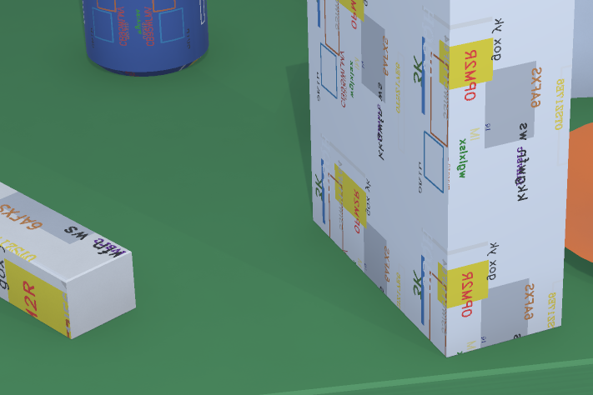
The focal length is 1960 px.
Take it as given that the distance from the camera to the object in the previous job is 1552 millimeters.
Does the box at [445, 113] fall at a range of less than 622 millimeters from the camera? No
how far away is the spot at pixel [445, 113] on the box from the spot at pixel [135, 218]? Approximately 255 millimeters
